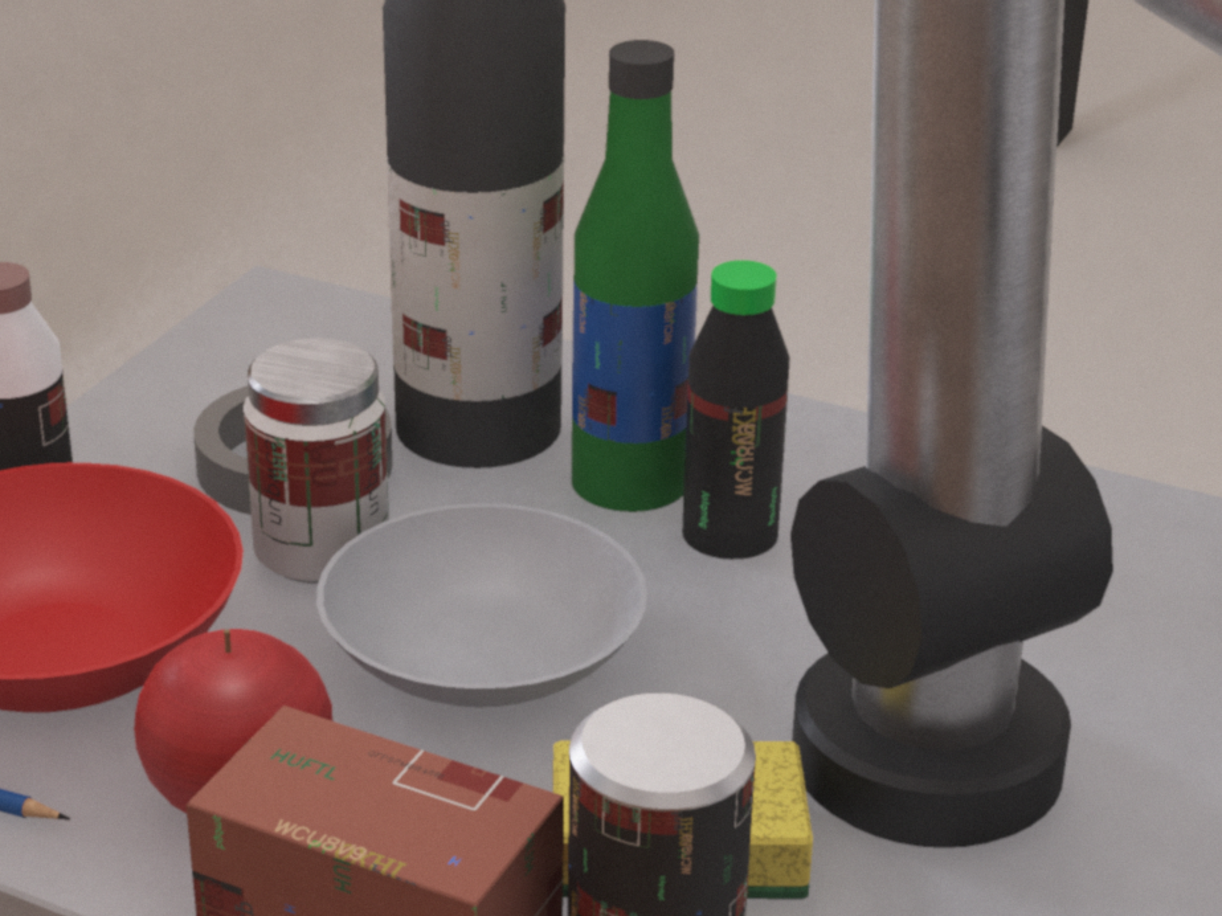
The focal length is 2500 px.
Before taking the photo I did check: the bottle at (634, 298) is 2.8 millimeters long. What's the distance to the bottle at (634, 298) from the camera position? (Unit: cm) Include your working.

2.8 millimeters can't be right, so I'll go by the picture.
Actual size: about 23.6 cm
Edge pixels: (632, 511), (639, 40)
Size in the image = sqrt((639 - 632)^2 + (511 - 40)^2) = 471 px
Depth = focal length * actual size / size in the image = 2500 * 23.6 / 471 = 125.3 cm
